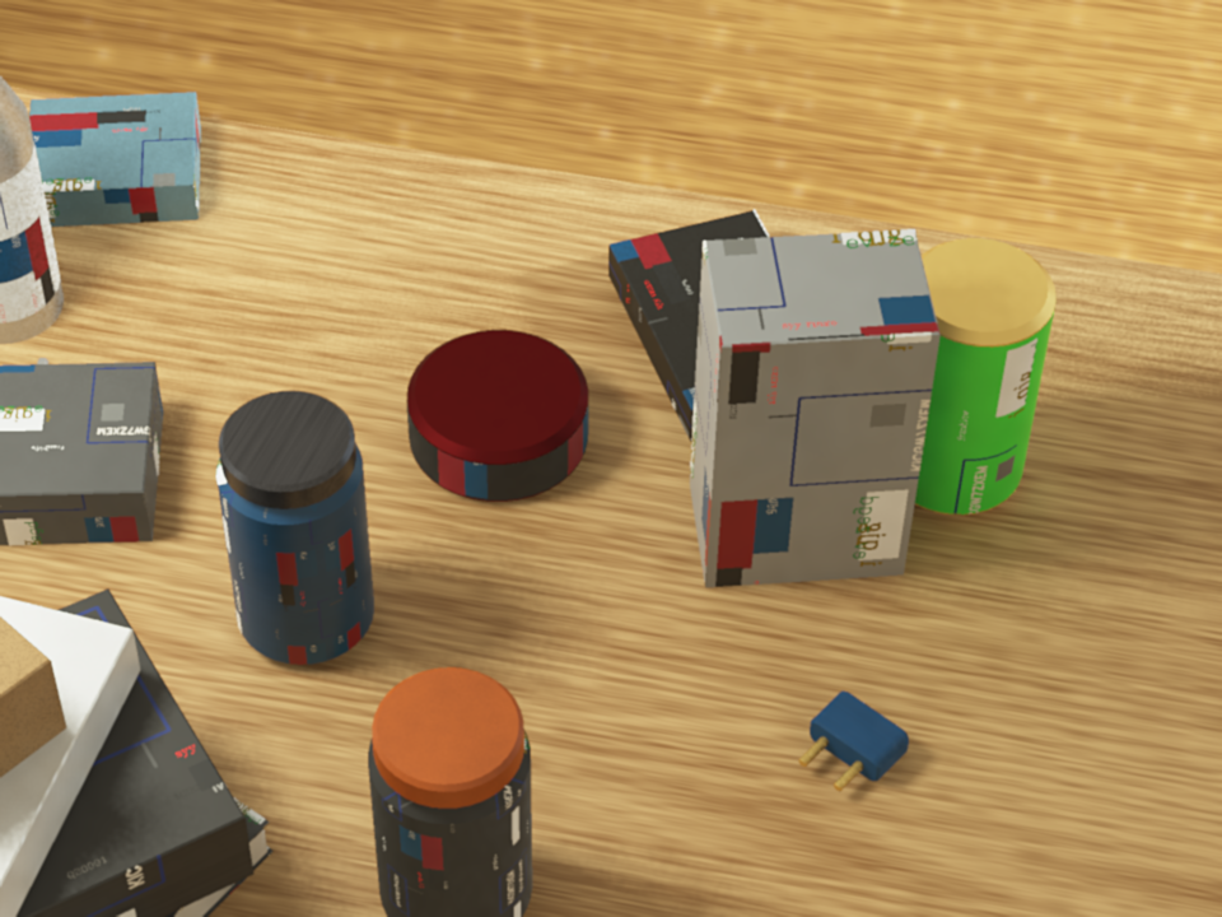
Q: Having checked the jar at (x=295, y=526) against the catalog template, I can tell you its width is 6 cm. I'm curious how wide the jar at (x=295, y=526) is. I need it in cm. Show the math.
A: True size = 6.0 cm (given)
So the width is 6.0 cm.
